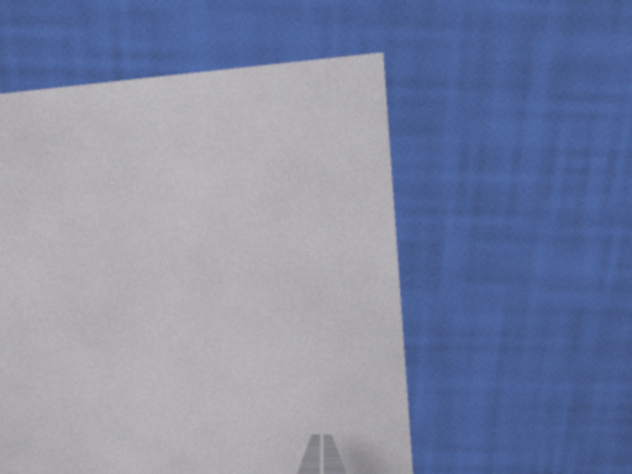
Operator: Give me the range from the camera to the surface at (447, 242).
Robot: 11.2 centimeters
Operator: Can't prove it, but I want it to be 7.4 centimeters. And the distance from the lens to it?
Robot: 11.2 centimeters
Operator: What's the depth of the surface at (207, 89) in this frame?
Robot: 10.2 centimeters
